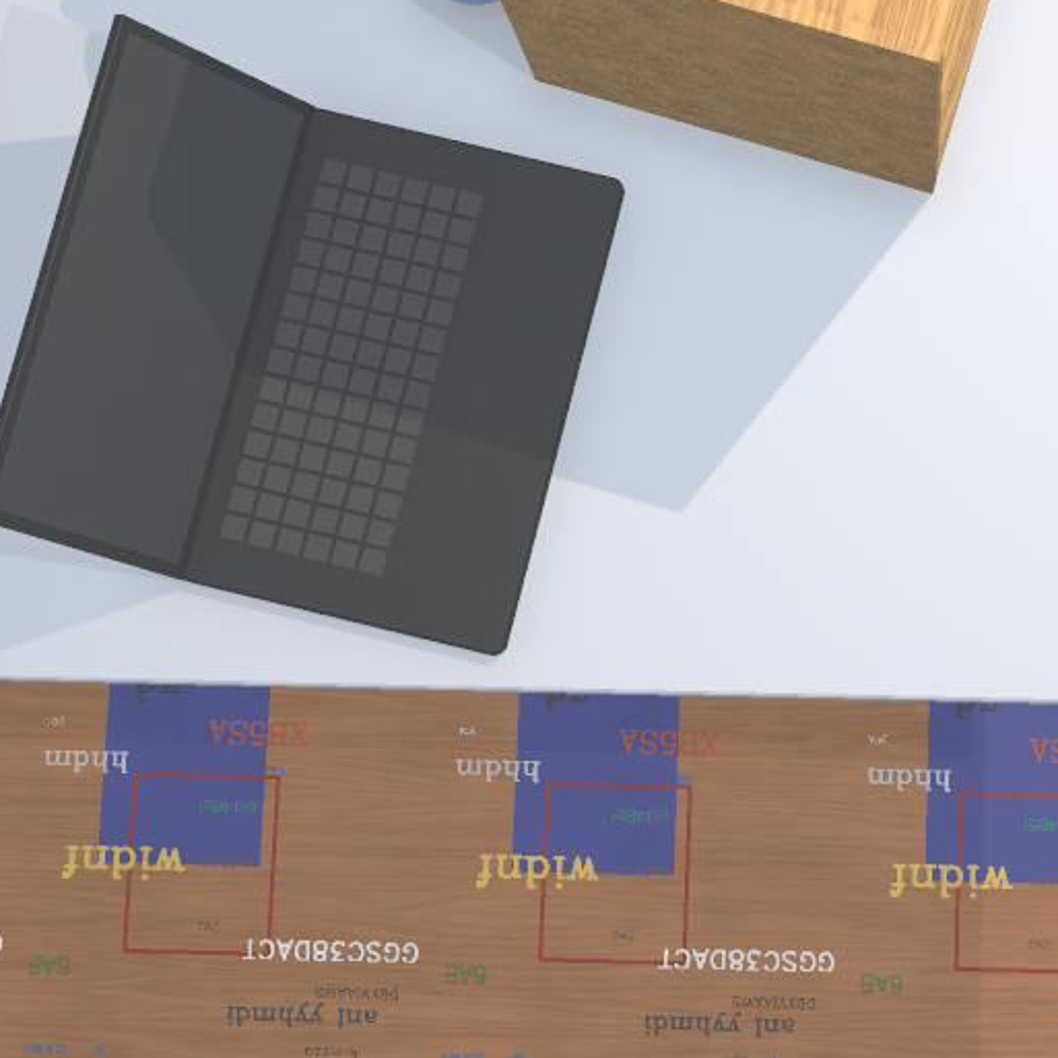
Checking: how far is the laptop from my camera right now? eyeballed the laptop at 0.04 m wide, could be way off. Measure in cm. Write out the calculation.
Physical size ≈ 36.7 cm
Edges: (41, 265), (565, 418)
Size in the image = √((565 - 41)² + (418 - 265)²) = 546 px
Focal length ≈ 3810 px
Depth = focal length × physical size / size in the image = 3810 × 36.7 / 546 = 256.1 cm
